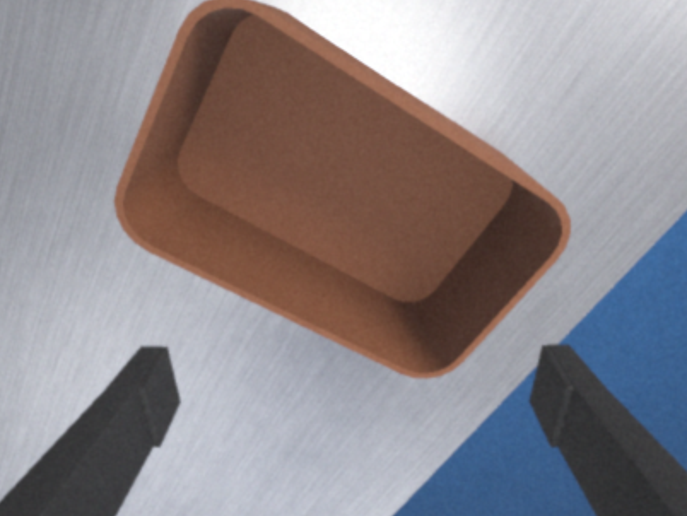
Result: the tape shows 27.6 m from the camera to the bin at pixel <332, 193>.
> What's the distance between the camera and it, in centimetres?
That 27.6 m doesn't fit this picture. I'd estimate 27.6 centimetres.
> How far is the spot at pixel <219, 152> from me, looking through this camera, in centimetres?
26.4 centimetres
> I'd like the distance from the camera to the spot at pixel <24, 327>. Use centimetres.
33.2 centimetres
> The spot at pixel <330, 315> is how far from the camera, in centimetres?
25.1 centimetres
